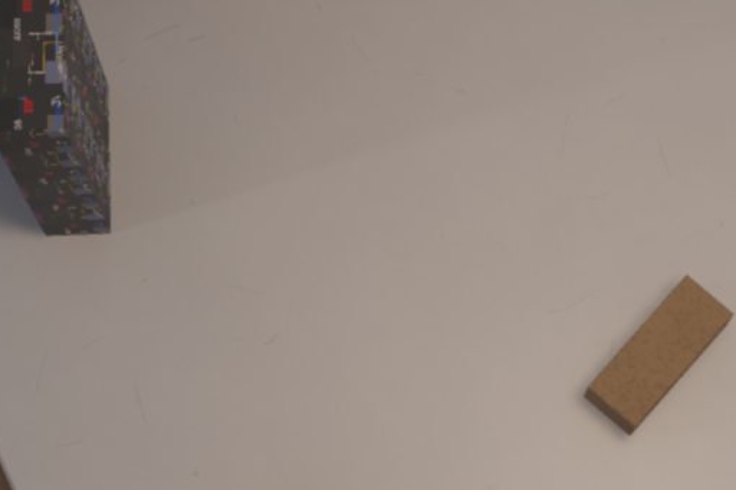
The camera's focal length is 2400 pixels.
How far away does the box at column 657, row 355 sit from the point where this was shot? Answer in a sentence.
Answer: It's 1.27 m away.
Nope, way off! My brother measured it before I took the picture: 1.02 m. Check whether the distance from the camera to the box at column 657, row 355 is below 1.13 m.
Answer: Yep.
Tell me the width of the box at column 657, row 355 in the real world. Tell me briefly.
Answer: 0.03 m wide.
